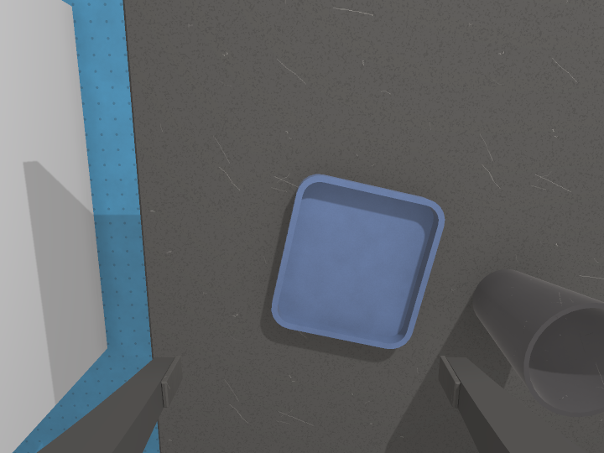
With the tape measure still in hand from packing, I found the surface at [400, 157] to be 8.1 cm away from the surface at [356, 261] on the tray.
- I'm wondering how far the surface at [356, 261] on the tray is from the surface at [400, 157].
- 8.1 cm
